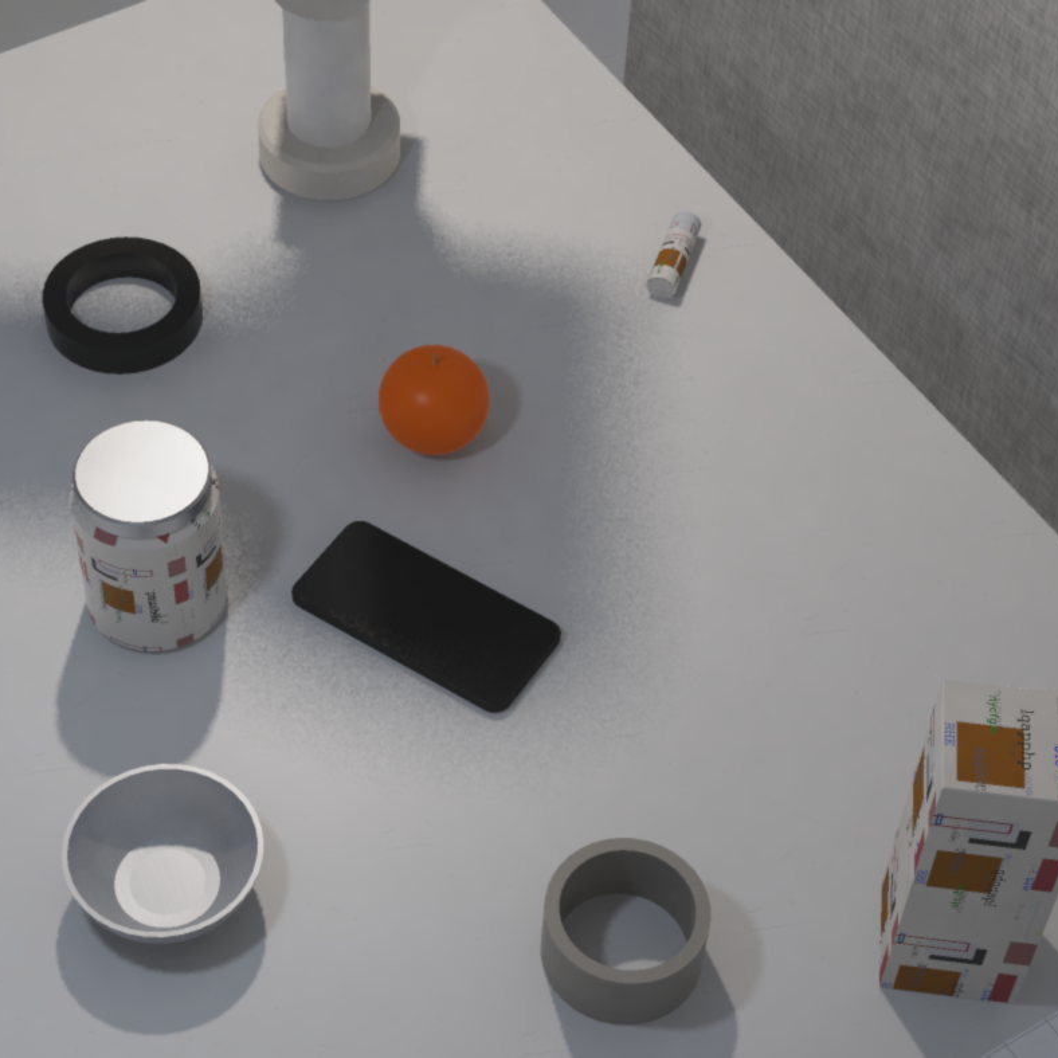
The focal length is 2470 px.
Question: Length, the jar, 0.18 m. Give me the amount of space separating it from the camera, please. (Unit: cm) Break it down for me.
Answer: Real span: about 18.0 cm (as stated)
Endpoints: (137, 421), (158, 650)
Span in the image = sqrt((158 - 137)^2 + (650 - 421)^2) = 230 px
Distance from the camera = focal length * real span / span in the image = 2470 * 18.0 / 230 = 193.3 cm
